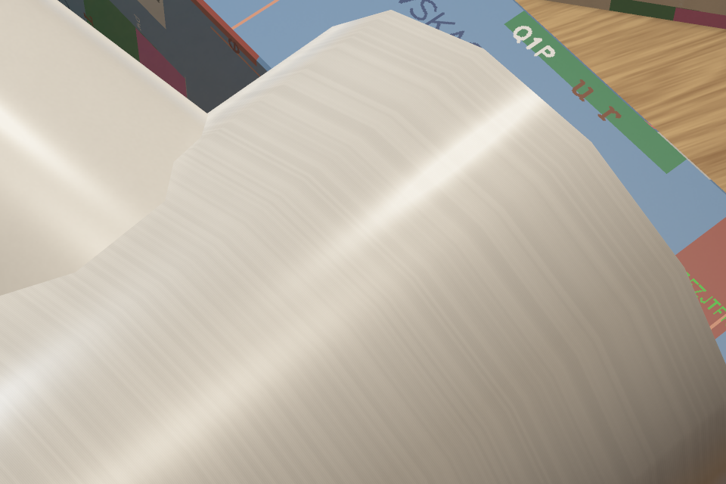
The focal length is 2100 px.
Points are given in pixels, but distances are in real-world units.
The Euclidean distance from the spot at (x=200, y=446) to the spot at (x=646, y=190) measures 178 mm.
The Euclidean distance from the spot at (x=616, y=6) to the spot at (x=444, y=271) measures 424 mm.
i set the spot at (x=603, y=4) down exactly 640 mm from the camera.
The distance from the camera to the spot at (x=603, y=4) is 640 mm.
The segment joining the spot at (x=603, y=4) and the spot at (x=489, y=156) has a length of 389 mm.
